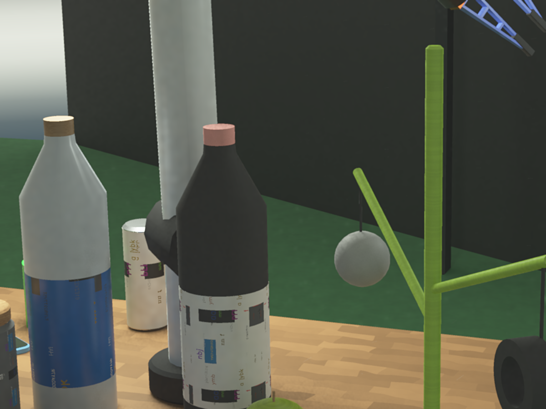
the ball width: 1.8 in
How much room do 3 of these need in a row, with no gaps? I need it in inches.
That comes to 5.4 in.
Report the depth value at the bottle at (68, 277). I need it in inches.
49.7 in.
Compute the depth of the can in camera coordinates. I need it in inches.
The camera is 61 in from the can.
